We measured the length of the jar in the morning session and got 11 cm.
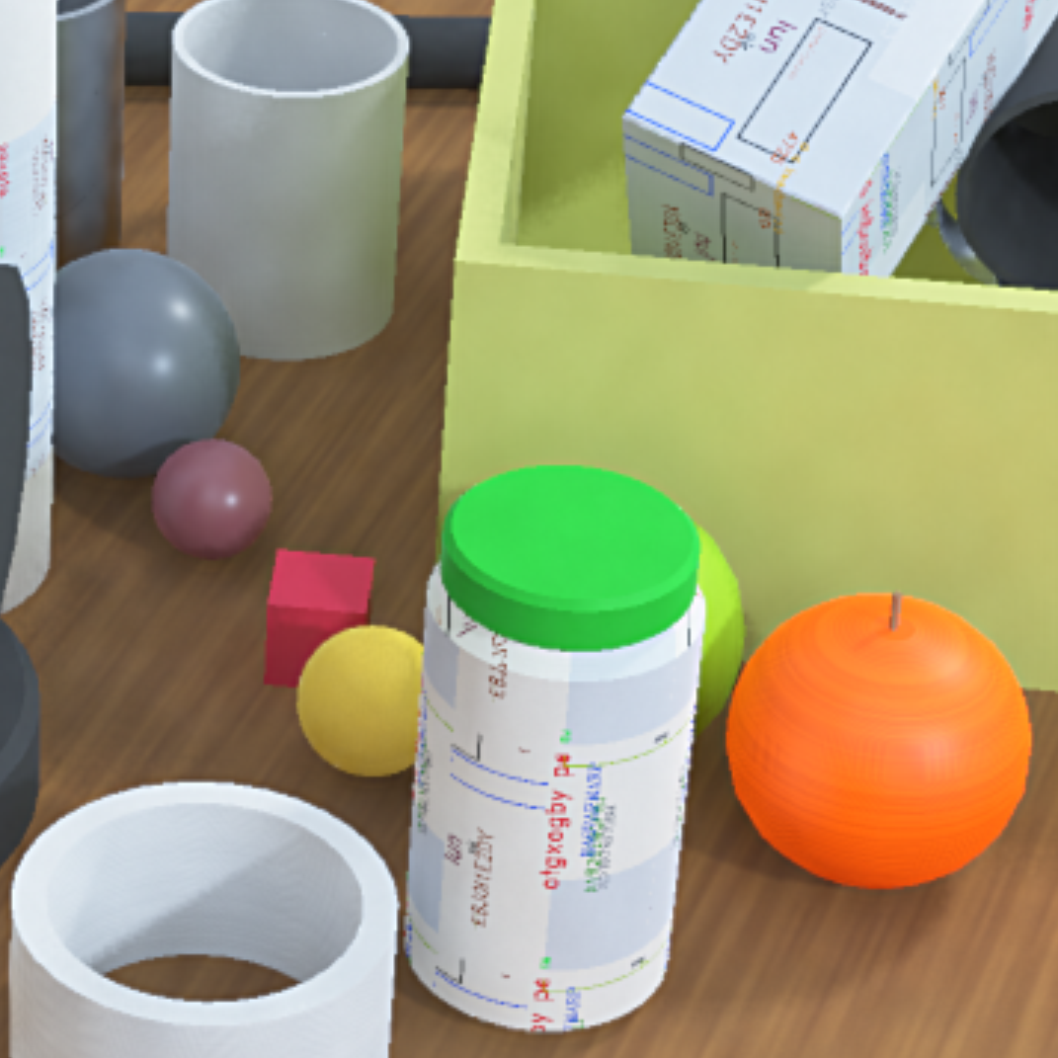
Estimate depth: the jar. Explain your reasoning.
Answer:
Real span = 11.0 cm, as given
Edges: (527, 1029), (578, 465)
Span in pixels = √((578 − 527)² + (1029 − 465)²) = 566 px
Focal length ≈ 4480 px
Distance = focal length × real span / span in pixels = 4480 × 11.0 / 566 = 87.1 cm
